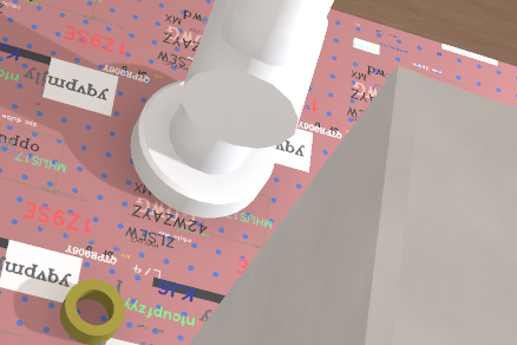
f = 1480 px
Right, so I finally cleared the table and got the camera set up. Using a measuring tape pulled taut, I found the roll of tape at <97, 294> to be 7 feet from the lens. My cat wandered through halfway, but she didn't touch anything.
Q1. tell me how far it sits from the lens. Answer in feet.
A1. 7 feet.

